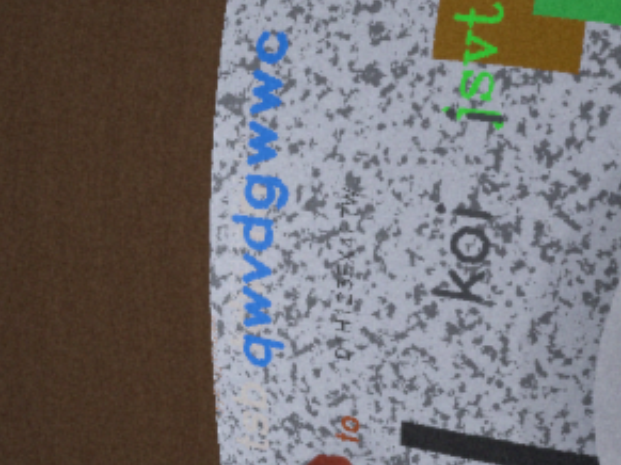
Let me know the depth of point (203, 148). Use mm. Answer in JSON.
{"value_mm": 936}
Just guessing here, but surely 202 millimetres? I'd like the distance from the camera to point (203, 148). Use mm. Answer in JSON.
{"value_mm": 936}
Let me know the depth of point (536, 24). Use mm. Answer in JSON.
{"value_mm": 145}
